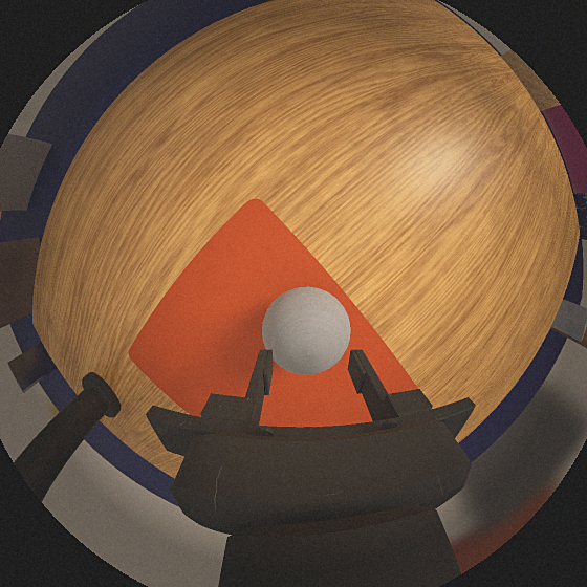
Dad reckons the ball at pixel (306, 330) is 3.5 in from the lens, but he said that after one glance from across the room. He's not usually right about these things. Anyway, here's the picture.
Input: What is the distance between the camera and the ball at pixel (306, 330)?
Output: Maybe 4.7 in.
